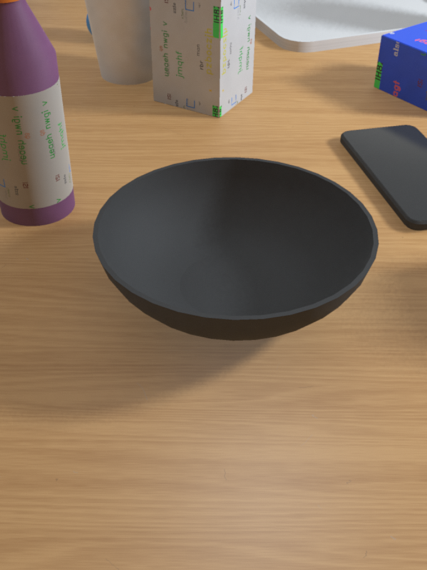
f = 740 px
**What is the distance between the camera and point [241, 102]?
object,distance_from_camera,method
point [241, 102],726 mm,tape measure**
726 mm

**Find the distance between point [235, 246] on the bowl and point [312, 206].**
Around 61 mm

